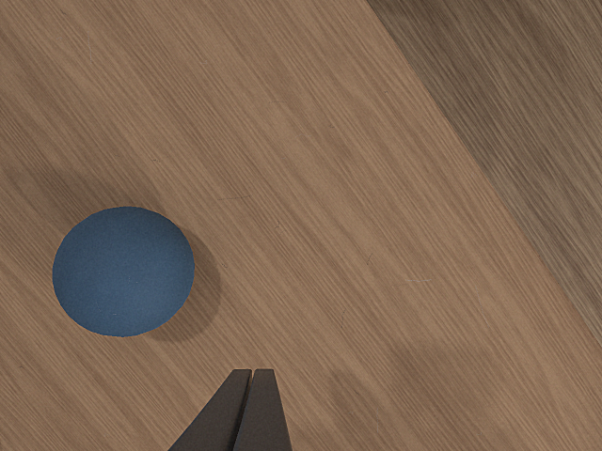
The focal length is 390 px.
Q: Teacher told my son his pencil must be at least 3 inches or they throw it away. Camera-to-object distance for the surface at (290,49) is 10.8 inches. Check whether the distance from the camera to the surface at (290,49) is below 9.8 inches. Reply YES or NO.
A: NO
